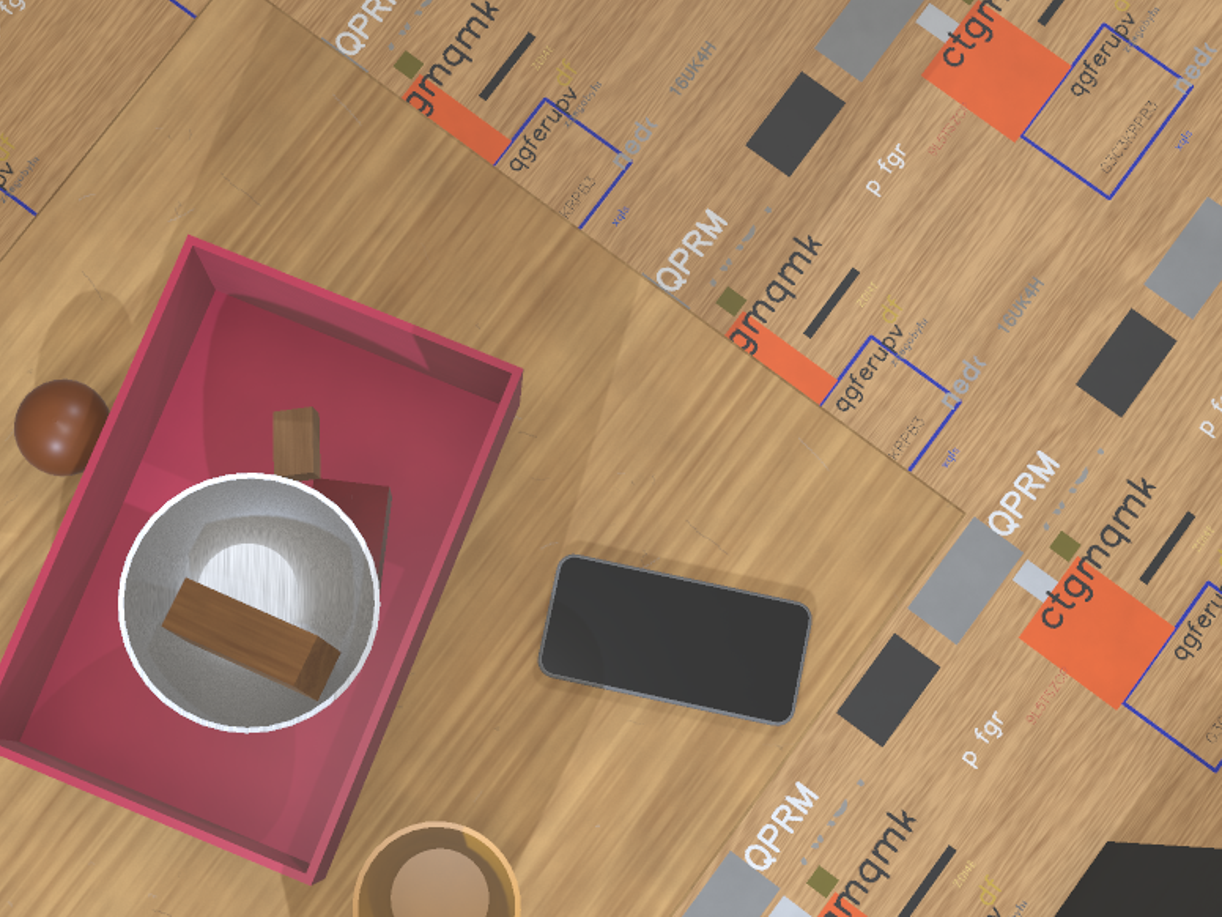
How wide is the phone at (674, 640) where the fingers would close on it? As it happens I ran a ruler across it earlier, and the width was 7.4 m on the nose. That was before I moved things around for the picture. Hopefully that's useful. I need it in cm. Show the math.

7.4 m can't be right, so I'll go by the picture.
Depth ≈ 139.1 cm
Edges: (662, 700), (688, 578)
Size in the image = √((688 - 662)² + (700 - 578)²) = 125 px
Focal length ≈ 2380 px
Real size = depth · size in the image / focal length = 139.1 · 125 / 2380 = 7.3 cm
